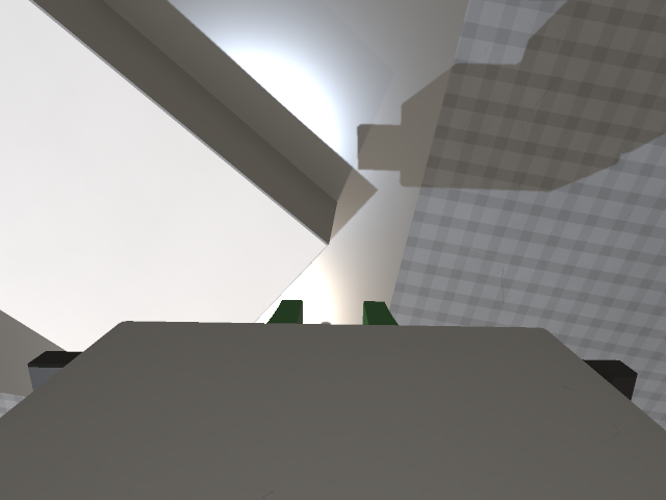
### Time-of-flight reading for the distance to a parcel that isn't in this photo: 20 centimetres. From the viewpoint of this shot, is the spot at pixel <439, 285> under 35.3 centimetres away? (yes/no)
yes

